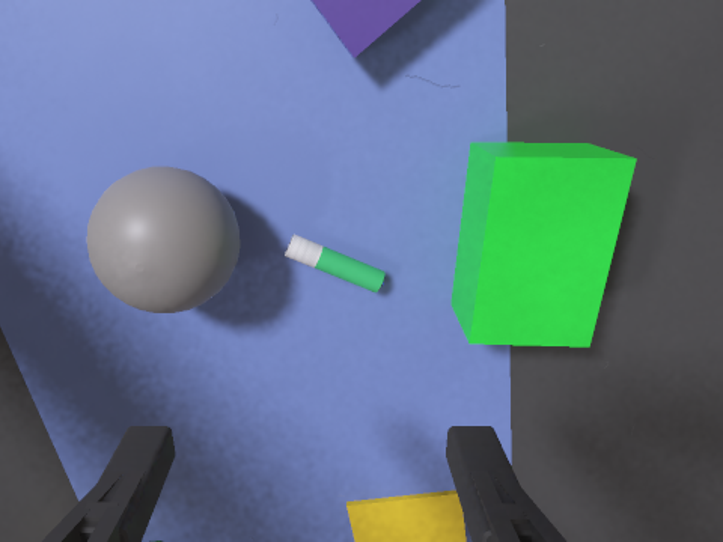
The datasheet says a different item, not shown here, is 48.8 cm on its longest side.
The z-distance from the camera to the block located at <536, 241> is 18.7 cm.
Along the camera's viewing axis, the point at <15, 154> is 19.9 cm out.
